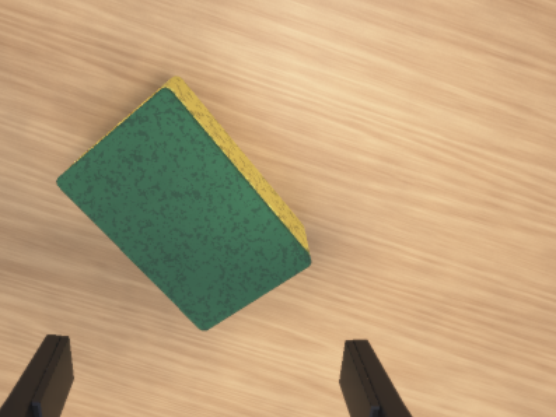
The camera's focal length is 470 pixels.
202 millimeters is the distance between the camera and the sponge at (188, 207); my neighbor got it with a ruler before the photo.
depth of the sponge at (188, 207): 202 millimeters
